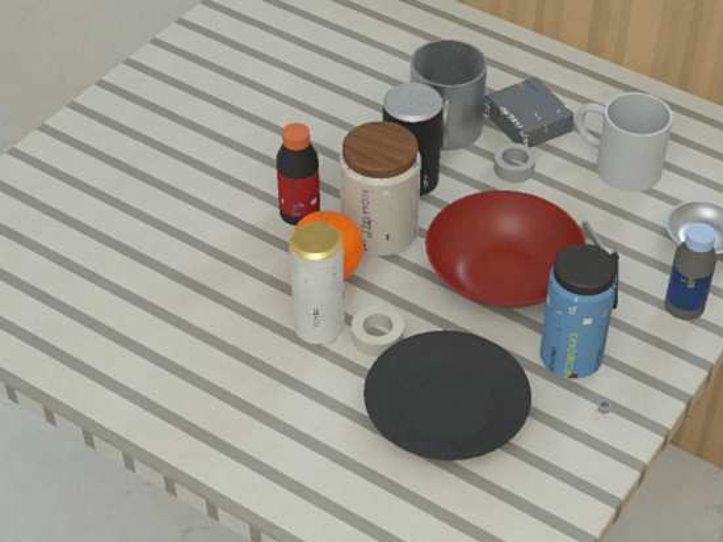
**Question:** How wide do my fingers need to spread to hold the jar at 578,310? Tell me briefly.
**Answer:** Maybe 0.06m.

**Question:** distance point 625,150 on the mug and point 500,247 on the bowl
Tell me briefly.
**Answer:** 0.18m or so.

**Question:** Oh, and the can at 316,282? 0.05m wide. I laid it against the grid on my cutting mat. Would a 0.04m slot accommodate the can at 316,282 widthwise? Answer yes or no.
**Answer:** no

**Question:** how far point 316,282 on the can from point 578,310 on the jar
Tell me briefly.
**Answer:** 0.25m

